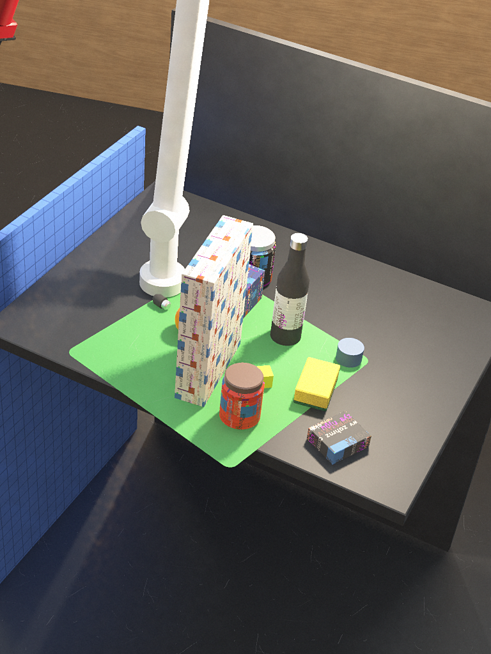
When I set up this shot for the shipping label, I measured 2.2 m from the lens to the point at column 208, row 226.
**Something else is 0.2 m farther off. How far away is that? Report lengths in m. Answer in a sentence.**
Going by the figure you gave, it's 2.4 m.

